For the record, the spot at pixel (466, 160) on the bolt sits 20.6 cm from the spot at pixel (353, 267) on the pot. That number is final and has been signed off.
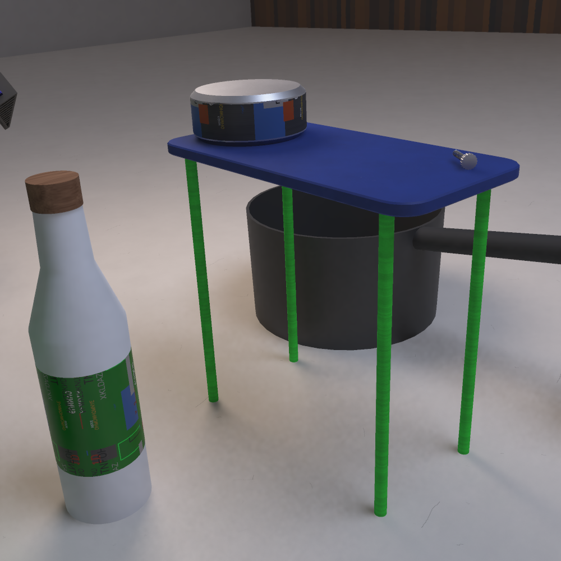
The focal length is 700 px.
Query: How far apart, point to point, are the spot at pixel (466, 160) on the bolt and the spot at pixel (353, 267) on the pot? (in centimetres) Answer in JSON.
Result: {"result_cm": 20.6}
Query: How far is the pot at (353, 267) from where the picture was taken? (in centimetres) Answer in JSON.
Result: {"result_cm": 55.8}
